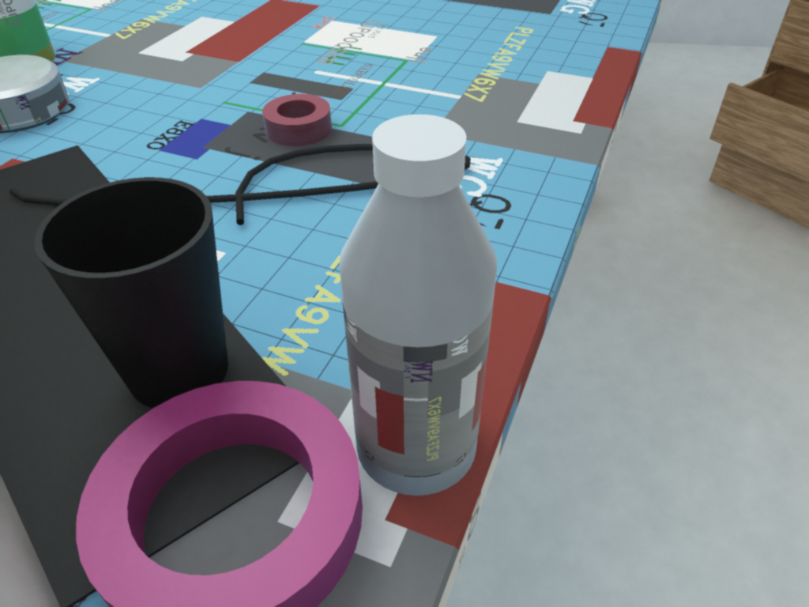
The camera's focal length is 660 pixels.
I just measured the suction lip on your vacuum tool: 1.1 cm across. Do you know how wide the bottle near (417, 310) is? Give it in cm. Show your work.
Depth: about 24.1 cm
Edges: (343, 305), (492, 305)
Span in pixels = 492 - 343 = 149 px
Actual span = depth * span in pixels / focal length = 24.1 * 149 / 660 = 5.4 cm
